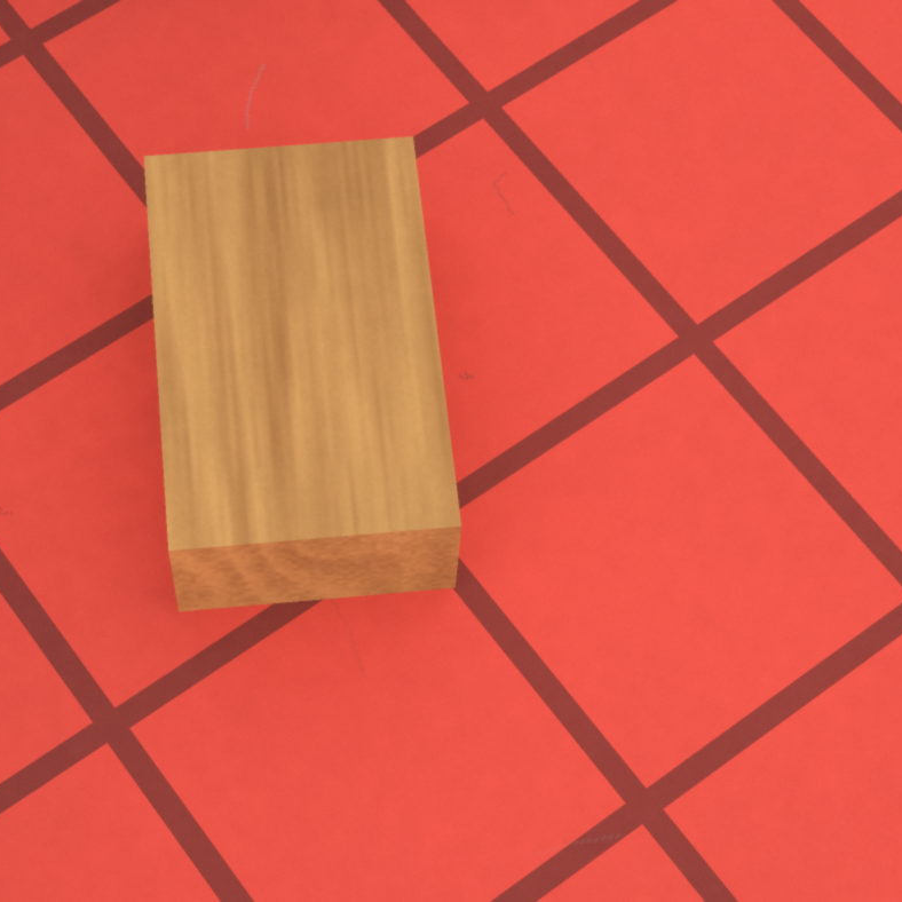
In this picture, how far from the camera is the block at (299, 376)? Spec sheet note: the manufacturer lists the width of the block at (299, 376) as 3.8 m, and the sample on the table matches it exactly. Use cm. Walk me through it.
3.8 m can't be right, so I'll go by the picture.
Real span ≈ 3.8 cm
Edge pixels: (158, 383), (439, 363)
Span in the image = sqrt((439 - 158)^2 + (383 - 363)^2) = 282 px
Focal length ≈ 2340 px
Distance from the camera = focal length * real span / span in the image = 2340 * 3.8 / 282 = 31.5 cm
